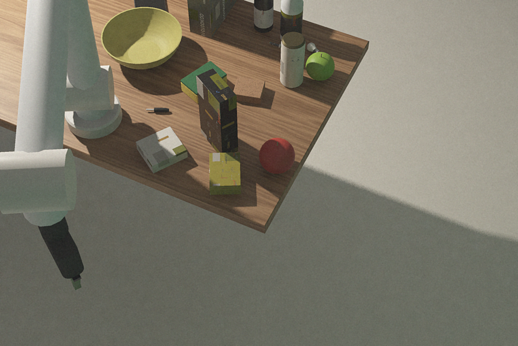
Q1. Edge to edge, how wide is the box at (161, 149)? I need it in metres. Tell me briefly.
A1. Approximately 0.09 m.

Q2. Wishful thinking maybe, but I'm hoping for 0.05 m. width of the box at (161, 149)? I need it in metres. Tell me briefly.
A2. Around 0.09 m across.

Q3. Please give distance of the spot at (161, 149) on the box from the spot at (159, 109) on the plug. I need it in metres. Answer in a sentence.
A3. It's about 0.13 m.

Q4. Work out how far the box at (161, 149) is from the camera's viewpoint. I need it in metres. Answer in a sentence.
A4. The camera is 1.73 m from the box at (161, 149).

